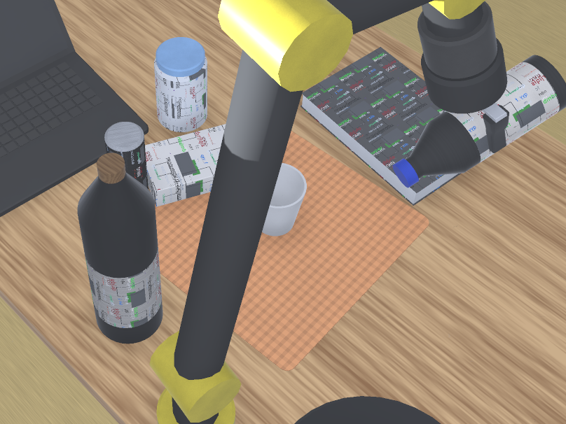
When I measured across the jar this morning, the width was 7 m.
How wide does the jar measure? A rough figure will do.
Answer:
I think there's been a mix-up: it looks like 7cm, not 7 m.
